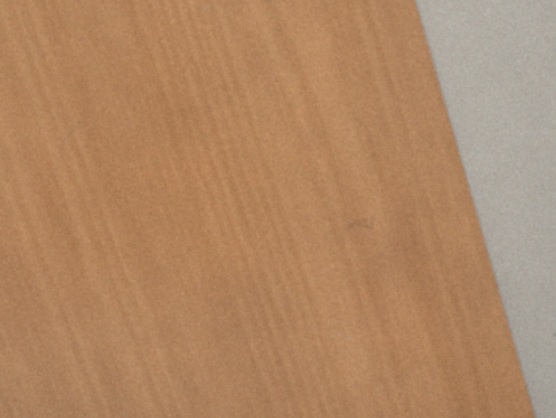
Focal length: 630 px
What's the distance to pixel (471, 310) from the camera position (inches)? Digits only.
5.4
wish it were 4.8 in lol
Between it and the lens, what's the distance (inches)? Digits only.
5.4
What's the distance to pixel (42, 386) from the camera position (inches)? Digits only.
5.3
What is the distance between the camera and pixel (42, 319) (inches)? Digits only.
5.2
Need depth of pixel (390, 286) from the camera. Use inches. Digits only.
5.3
